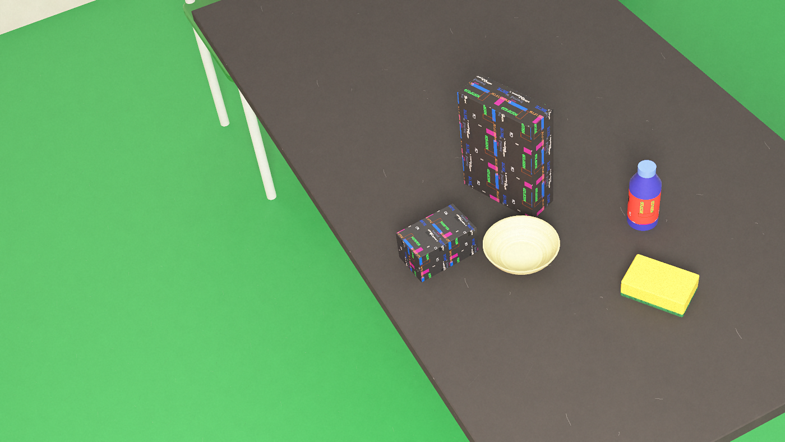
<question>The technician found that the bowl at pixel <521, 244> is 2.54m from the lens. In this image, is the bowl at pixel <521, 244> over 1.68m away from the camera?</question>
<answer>Yes</answer>
